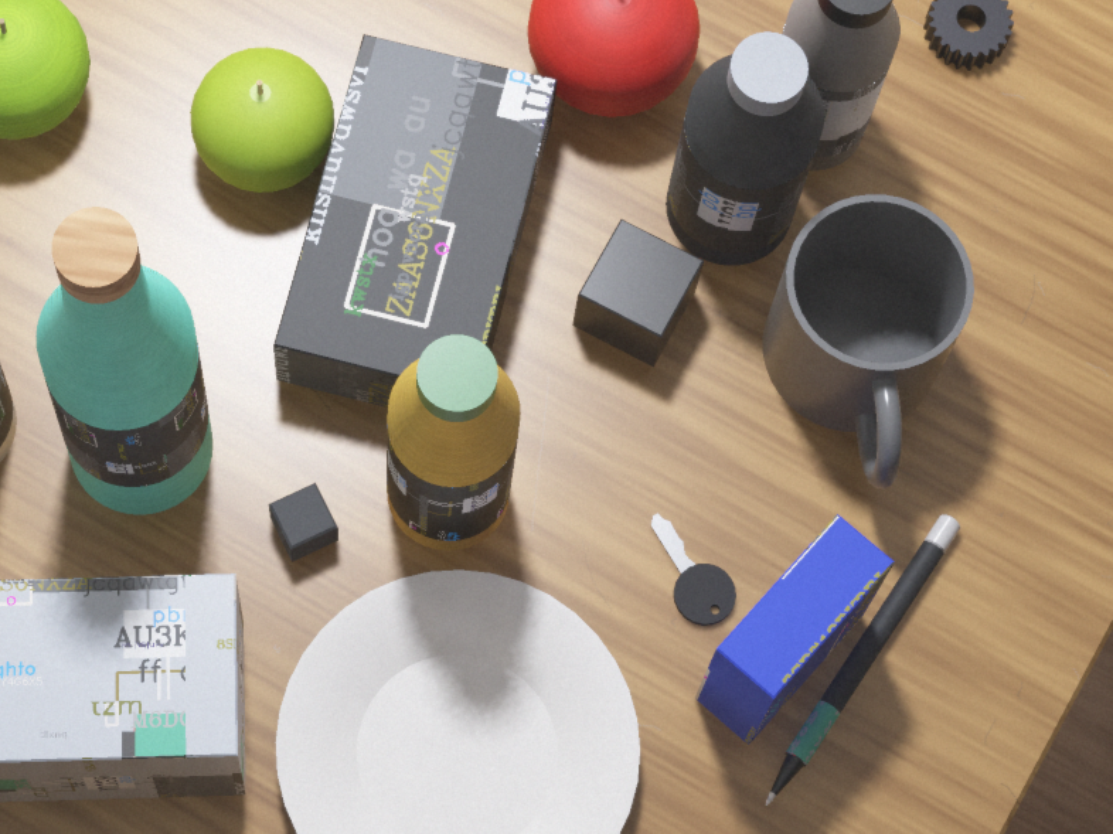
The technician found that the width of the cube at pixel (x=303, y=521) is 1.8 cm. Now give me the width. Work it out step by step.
Actual size = 1.8 cm (from the question)
Answer: 1.8 cm
